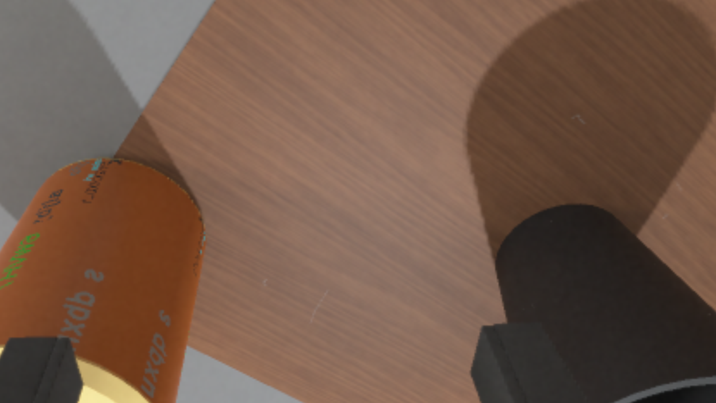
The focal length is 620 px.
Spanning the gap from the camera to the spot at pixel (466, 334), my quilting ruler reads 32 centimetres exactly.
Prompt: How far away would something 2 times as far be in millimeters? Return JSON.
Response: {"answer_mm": 640}

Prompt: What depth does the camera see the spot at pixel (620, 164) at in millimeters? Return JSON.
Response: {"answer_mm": 271}

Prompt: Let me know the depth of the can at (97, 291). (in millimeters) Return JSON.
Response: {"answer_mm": 181}

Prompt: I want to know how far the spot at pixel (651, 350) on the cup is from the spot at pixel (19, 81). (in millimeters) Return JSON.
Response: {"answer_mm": 239}

